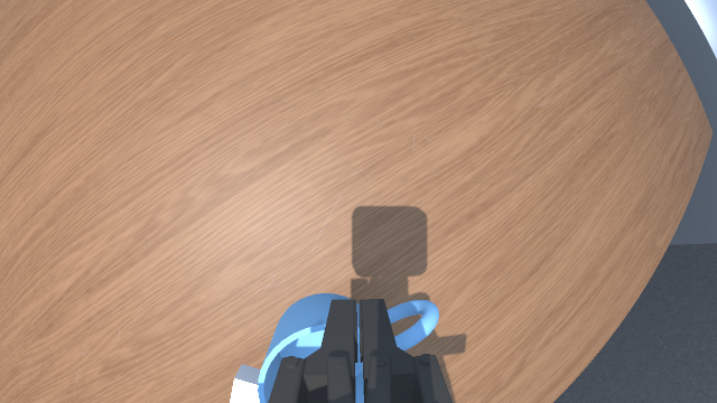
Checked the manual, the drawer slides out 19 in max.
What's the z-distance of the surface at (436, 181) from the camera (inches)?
9.7

